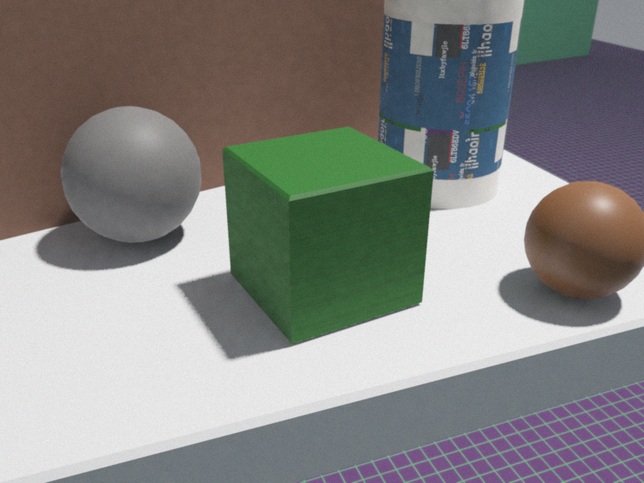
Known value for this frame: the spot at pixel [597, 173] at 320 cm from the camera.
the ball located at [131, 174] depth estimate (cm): 28
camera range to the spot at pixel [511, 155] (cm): 44
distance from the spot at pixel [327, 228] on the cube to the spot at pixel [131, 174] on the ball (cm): 10
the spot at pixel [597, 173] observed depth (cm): 320
